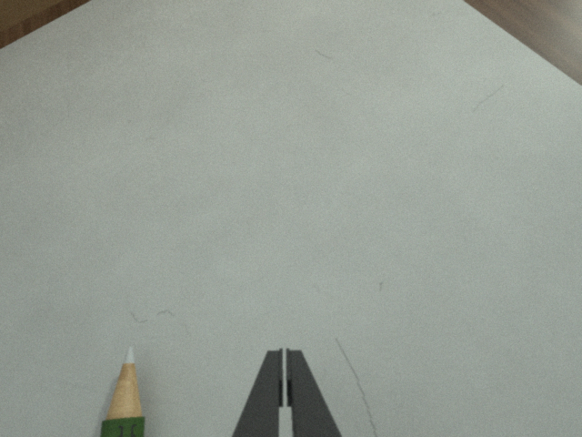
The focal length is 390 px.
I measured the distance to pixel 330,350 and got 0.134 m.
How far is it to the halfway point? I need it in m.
0.067 m
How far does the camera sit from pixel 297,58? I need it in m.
approximately 0.204 m
